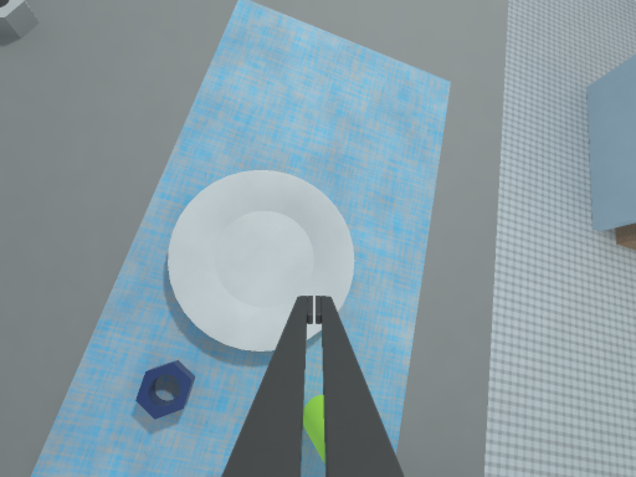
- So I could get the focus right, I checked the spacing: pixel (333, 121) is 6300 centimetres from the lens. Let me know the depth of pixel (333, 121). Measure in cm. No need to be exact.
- It looks closer to 33 centimetres, so I'd double-check that 6300 centimetres.
